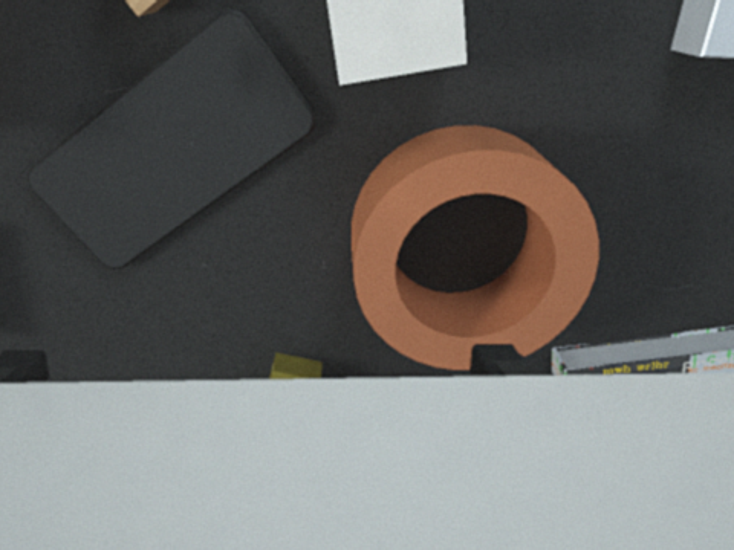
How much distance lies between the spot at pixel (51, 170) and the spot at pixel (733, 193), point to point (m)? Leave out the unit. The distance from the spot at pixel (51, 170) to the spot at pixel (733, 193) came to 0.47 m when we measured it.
0.47
